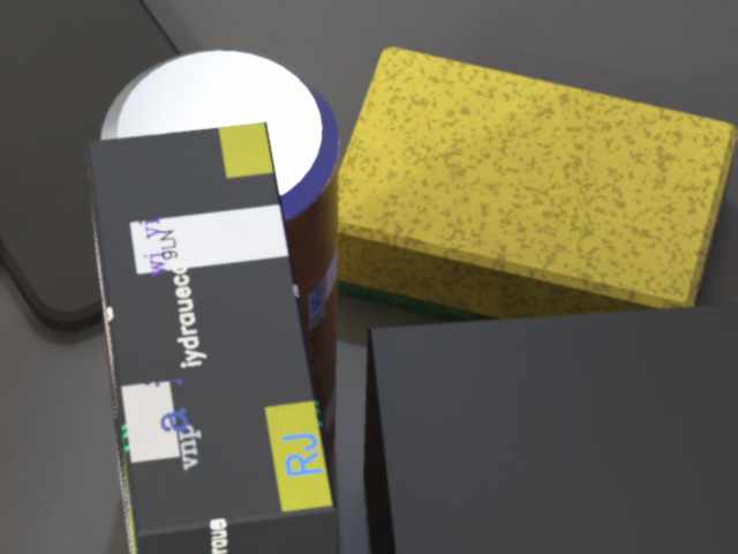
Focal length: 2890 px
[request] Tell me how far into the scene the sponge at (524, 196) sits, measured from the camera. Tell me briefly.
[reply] 29.8 in, roughly.
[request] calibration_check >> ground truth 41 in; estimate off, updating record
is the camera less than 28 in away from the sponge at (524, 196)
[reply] no
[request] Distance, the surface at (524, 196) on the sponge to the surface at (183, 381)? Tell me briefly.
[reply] It comes to 12.3 in.
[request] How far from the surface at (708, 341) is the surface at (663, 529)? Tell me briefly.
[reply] It comes to 2.9 in.
